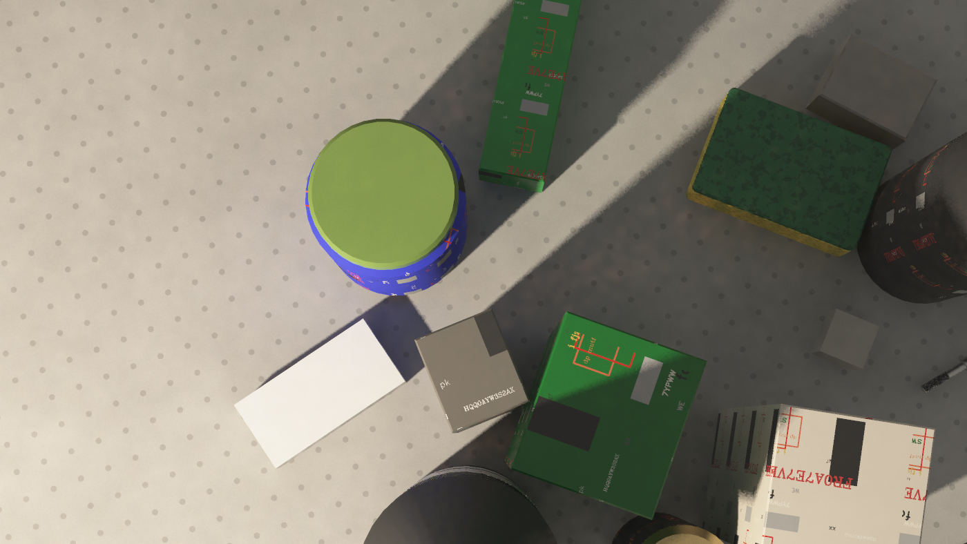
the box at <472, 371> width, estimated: 3.7 cm
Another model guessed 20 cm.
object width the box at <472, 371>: 3.7 cm
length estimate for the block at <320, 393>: 8.6 cm
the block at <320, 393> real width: 4.2 cm
